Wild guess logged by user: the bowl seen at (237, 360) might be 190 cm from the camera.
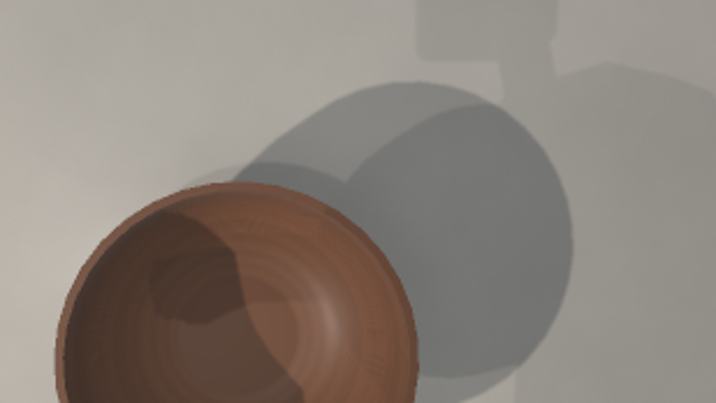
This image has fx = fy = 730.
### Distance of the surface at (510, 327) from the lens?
The depth is 30.8 cm.

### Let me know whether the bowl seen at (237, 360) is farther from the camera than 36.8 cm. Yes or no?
no

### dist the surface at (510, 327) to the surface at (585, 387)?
Estimated: 4.1 cm.

